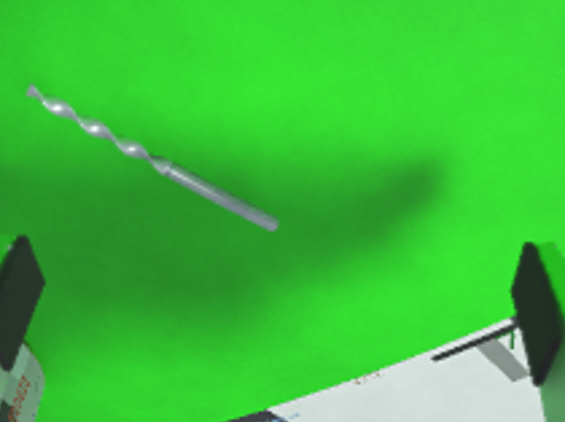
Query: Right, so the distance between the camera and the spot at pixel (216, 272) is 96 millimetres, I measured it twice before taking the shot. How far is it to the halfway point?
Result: 48 millimetres
